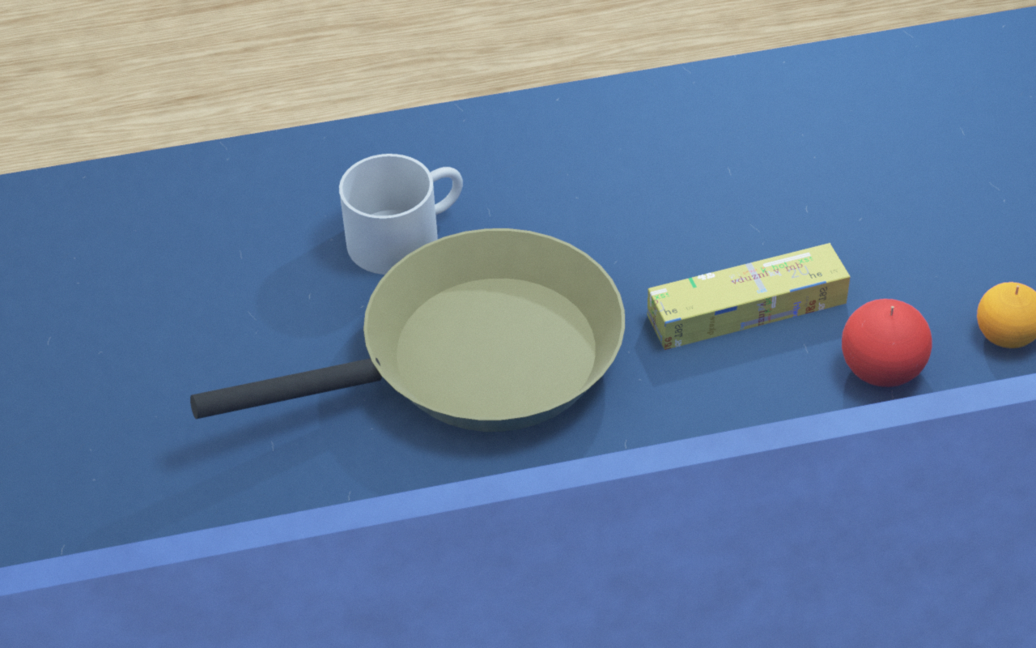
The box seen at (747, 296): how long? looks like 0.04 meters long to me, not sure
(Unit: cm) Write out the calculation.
Distance from the camera ≈ 179.4 cm
Opposite edges: (650, 320), (846, 271)
Span in pixels = √((846 - 650)² + (320 - 271)²) = 202 px
Focal length ≈ 1920 px
Actual span = distance from the camera · span in pixels / focal length = 179.4 · 202 / 1920 = 18.9 cm
